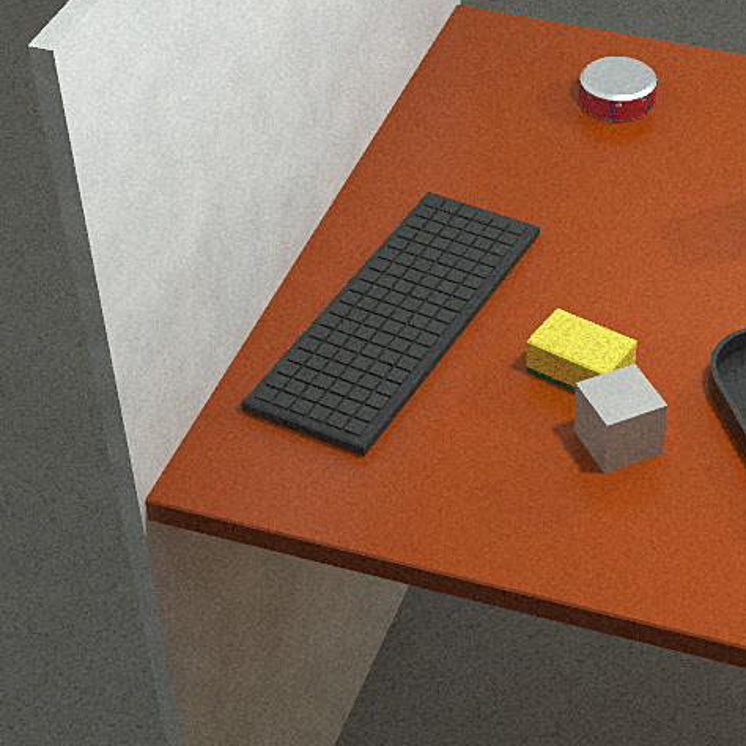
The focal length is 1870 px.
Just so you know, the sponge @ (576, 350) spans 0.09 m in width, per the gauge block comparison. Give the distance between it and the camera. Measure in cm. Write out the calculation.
True span = 9.0 cm (as stated)
Opposite edges: (533, 336), (613, 369)
Span in the image = √((613 - 533)² + (369 - 336)²) = 87 px
Distance = focal length · true span / span in the image = 1870 · 9.0 / 87 = 193.4 cm
